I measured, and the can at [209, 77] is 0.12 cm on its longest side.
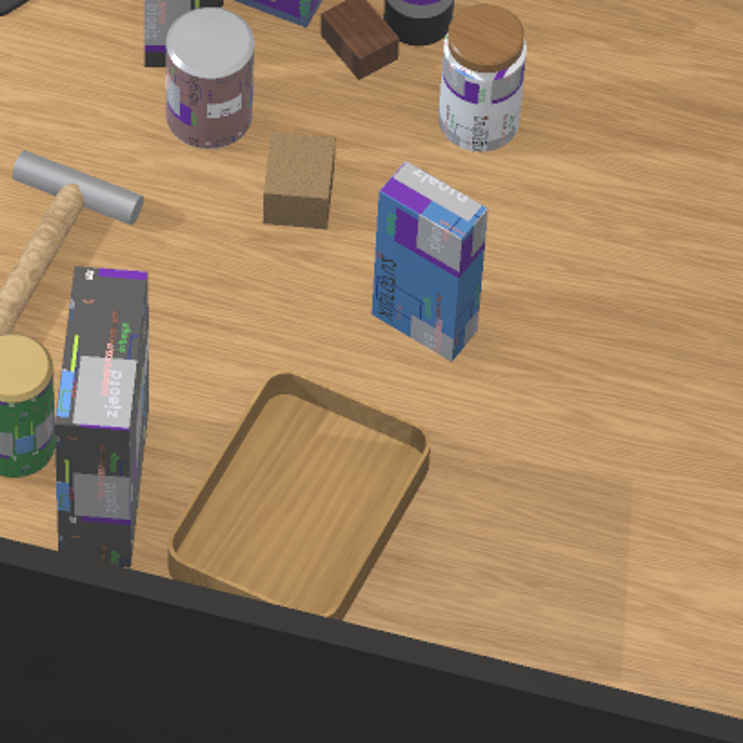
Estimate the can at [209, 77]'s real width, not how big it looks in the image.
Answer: 0.07 meters
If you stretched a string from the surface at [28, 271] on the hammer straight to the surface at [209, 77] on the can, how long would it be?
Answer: 0.22 meters
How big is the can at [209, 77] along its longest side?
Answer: It looks closer to 0.12 meters, so I'd double-check that 0.12 cm.
